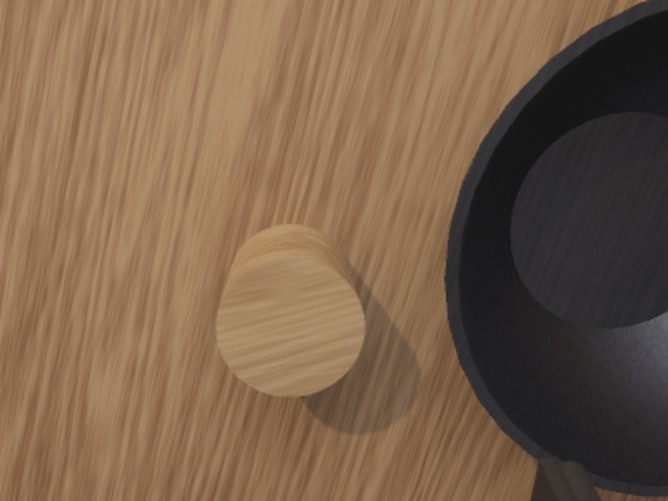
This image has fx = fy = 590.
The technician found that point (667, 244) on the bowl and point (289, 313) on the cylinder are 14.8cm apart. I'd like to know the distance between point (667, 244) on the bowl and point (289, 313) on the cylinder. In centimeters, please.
14.8cm
